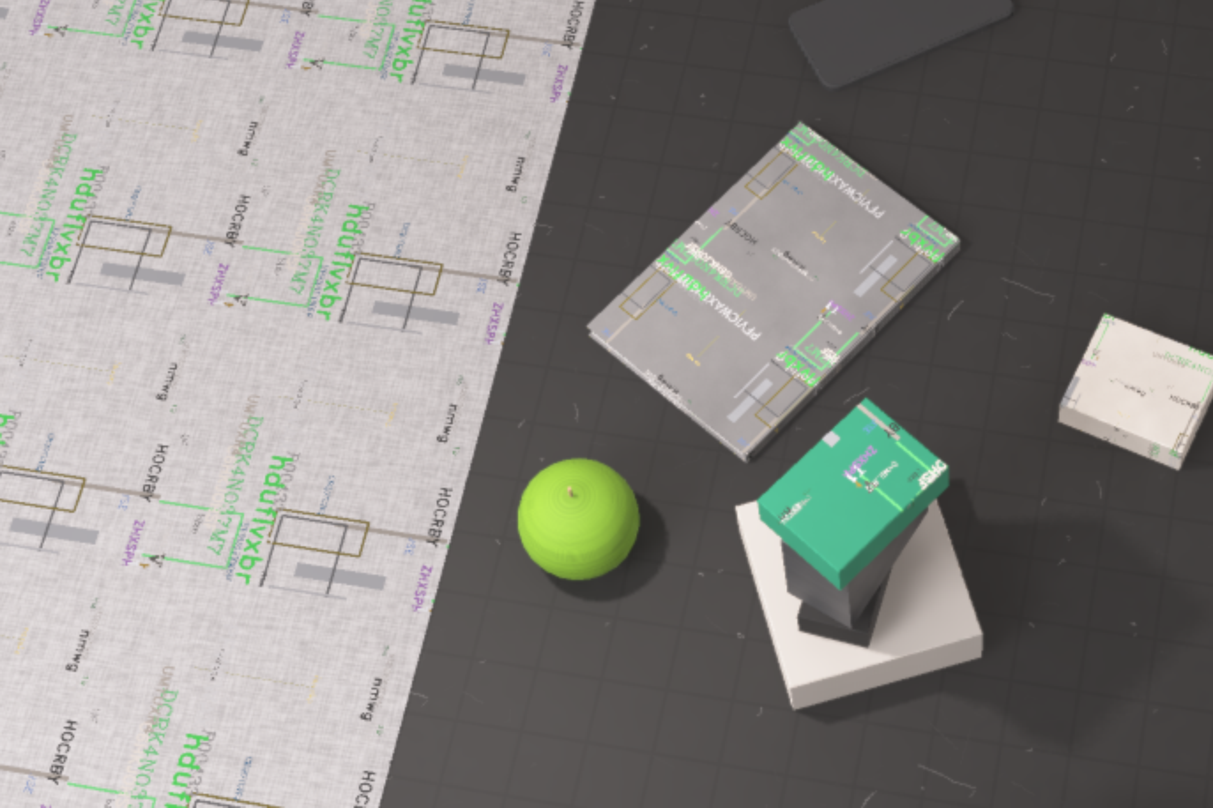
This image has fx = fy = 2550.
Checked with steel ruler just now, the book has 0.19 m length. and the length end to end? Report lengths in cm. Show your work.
True size ≈ 19.0 cm (as stated)
No estimate is needed, so the answer is 19.0 cm.
